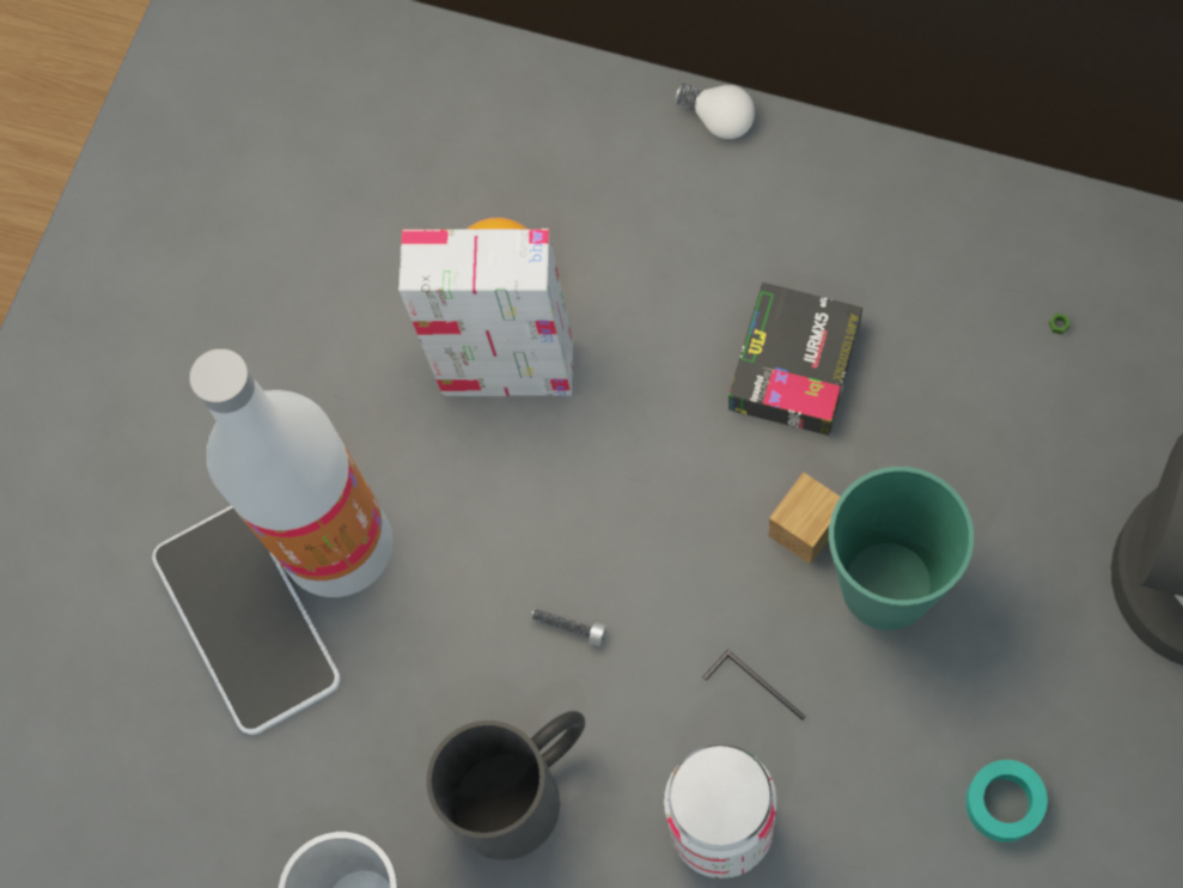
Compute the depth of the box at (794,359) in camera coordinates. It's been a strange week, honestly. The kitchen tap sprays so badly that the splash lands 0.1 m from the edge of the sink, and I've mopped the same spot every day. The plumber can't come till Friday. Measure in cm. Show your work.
Physical size ≈ 7.4 cm
Opposite edges: (744, 344), (846, 372)
Size in the image = √((846 − 744)² + (372 − 344)²) = 106 px
Focal length ≈ 1840 px
Depth = focal length × physical size ÷ size in the image = 1840 × 7.4 ÷ 106 = 128.5 cm
